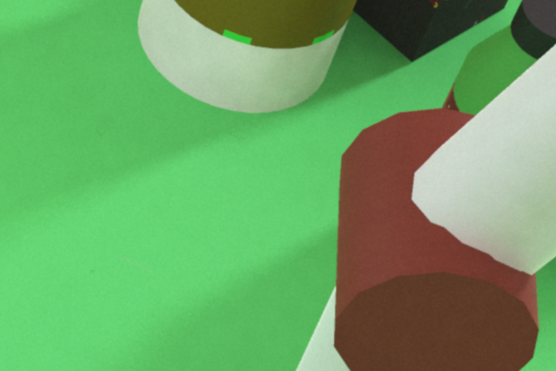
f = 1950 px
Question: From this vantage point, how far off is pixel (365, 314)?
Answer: Approximately 55.7 cm.

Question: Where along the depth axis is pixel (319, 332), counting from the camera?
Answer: Approximately 61.4 cm.

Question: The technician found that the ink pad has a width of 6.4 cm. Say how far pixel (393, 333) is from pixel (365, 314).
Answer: Approximately 1.2 cm.

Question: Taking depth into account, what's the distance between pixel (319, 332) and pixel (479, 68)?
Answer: Approximately 18.1 cm.

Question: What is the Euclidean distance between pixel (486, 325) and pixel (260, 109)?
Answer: Approximately 30.1 cm.

